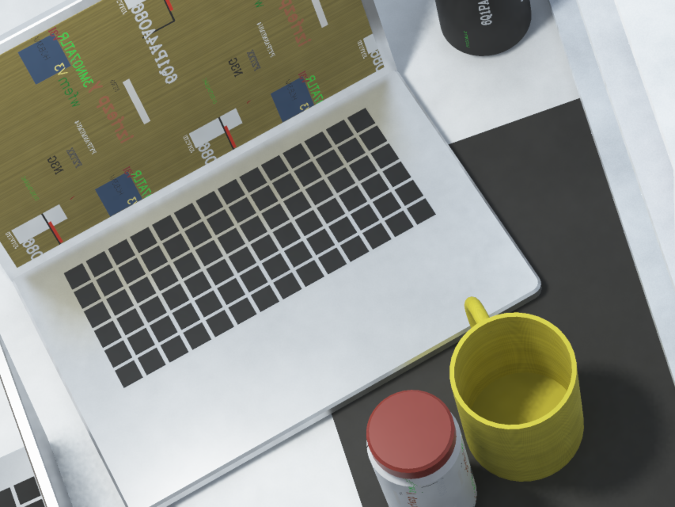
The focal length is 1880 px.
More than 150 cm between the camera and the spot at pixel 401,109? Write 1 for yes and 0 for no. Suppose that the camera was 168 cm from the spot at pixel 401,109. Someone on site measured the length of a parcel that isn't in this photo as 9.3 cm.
1

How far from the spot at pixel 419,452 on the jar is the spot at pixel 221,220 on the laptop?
It comes to 36.4 cm.

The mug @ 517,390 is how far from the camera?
154.7 cm.

